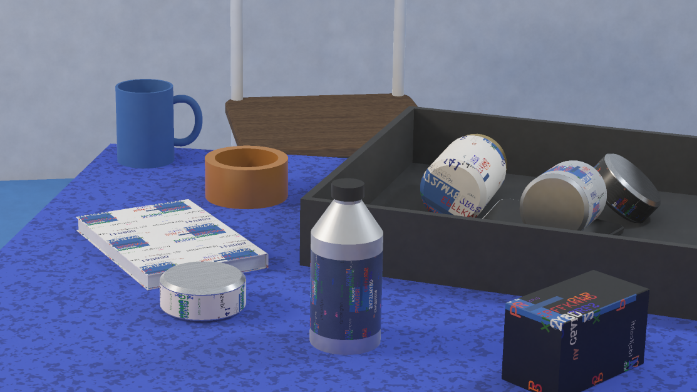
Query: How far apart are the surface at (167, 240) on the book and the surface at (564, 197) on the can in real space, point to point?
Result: approximately 43 centimetres
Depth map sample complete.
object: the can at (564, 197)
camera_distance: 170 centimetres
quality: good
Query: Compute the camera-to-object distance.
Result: 170 centimetres
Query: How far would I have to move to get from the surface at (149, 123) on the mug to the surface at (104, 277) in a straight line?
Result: approximately 39 centimetres
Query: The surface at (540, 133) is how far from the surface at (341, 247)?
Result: approximately 60 centimetres
